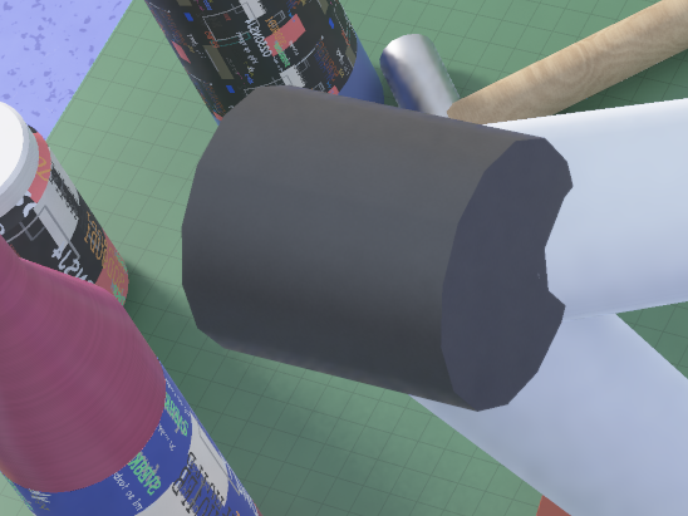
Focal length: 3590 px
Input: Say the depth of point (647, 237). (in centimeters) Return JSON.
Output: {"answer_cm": 92.9}
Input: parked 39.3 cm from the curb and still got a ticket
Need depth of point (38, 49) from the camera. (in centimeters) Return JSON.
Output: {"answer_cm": 301.4}
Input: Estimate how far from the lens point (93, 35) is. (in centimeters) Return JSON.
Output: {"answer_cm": 300.3}
